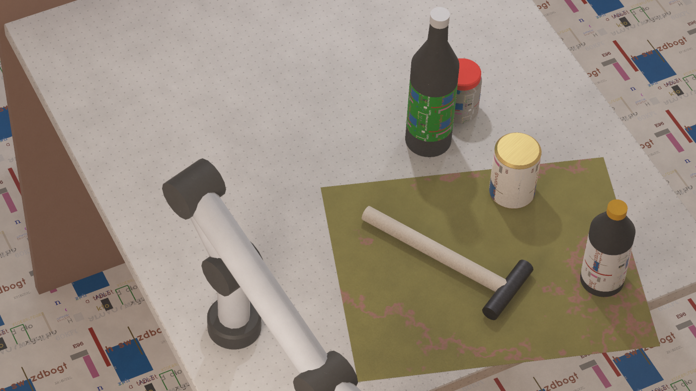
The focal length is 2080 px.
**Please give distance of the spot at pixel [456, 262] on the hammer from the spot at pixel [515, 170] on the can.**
0.17m

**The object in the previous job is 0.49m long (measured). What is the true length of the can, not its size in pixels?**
0.13m

